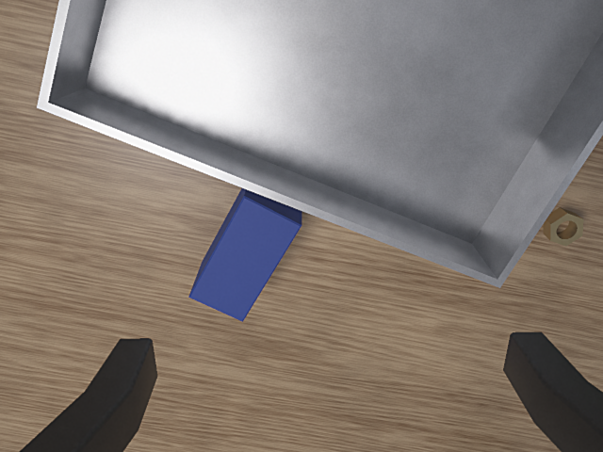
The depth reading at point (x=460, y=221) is 308 millimetres.
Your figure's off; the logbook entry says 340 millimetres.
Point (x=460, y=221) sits 340 millimetres from the camera.
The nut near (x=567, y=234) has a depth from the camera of 341 millimetres.
